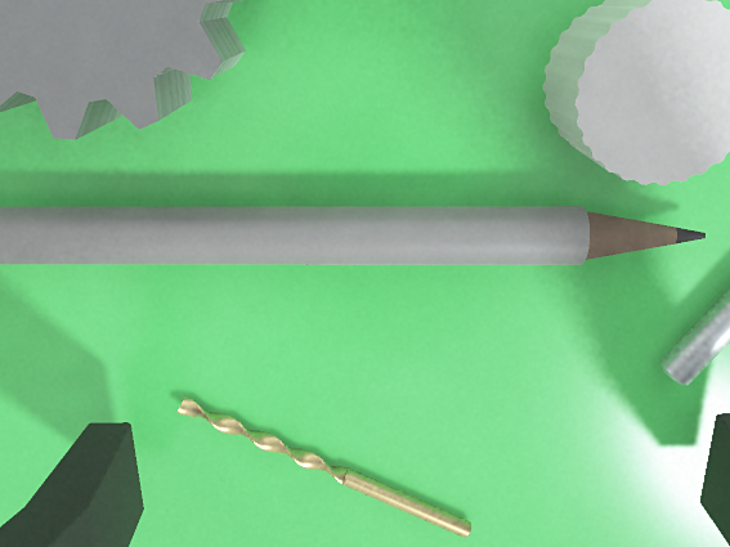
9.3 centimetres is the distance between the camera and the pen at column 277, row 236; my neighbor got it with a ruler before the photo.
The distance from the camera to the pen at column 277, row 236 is 9.3 centimetres.
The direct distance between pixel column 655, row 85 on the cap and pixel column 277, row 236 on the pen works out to 4.7 centimetres.
